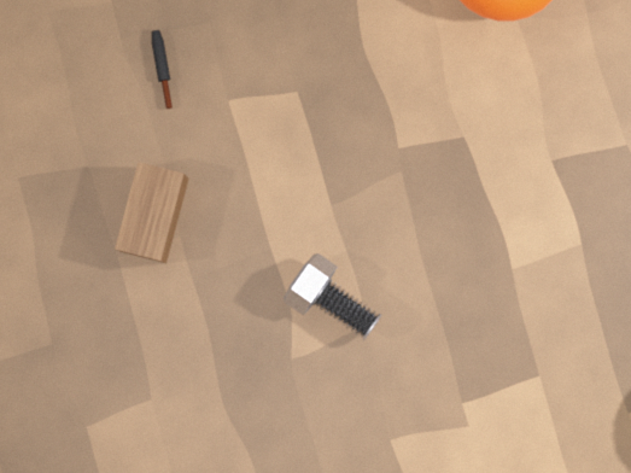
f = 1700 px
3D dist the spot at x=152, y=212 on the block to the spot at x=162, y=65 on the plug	9.5 centimeters.
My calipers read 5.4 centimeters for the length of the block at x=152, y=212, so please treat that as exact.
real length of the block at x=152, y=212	5.4 centimeters.
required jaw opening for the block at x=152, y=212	3.1 centimeters.
